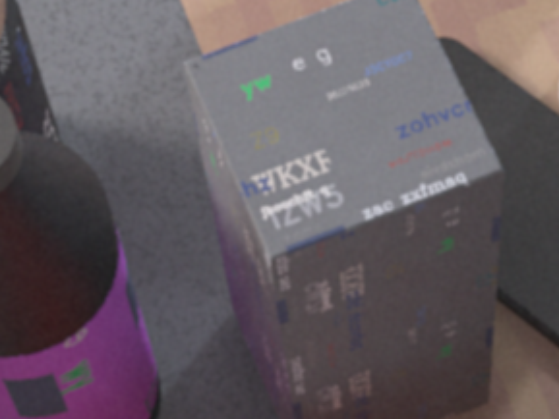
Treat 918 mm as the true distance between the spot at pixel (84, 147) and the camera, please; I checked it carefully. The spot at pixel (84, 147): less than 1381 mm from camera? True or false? true
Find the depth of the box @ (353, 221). roughly 681 mm
